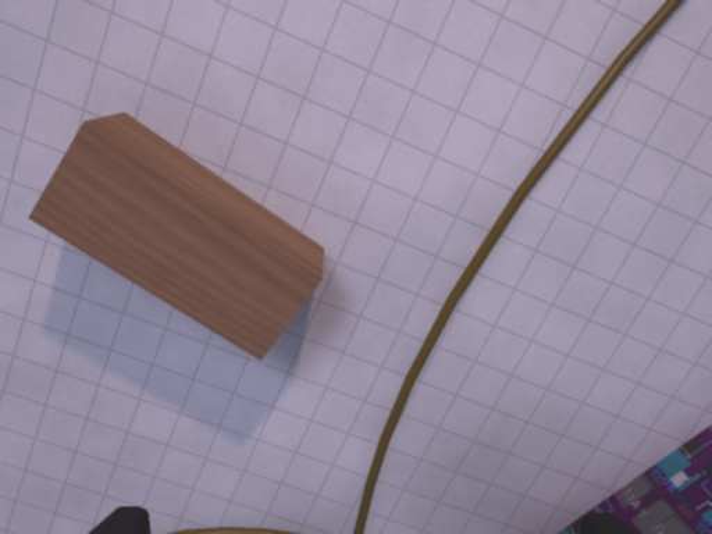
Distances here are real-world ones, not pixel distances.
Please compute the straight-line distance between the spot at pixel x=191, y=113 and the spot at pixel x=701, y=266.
179 millimeters
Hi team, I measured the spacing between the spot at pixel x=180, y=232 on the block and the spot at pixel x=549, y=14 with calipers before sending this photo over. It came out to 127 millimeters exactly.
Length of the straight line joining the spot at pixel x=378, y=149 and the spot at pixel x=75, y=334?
123 millimeters
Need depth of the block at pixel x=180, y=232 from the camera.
165 millimeters
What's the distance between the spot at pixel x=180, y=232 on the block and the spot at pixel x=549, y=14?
127 millimeters
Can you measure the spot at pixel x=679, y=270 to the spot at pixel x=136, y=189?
179 millimeters
